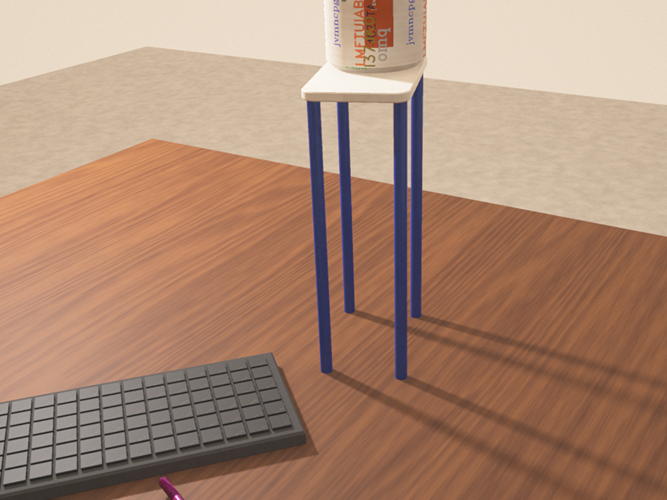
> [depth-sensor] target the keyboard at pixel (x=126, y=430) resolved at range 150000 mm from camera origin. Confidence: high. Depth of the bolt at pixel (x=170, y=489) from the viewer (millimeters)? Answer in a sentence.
Its depth is about 617 mm.
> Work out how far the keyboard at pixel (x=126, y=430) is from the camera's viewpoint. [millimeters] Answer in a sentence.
Roughly 682 mm. The 150000 mm figure must have the wrong number or unit.
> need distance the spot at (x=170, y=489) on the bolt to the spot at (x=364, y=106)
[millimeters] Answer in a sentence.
The distance is about 4139 mm.
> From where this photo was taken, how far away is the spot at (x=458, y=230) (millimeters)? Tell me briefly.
Estimated at 1055 mm.
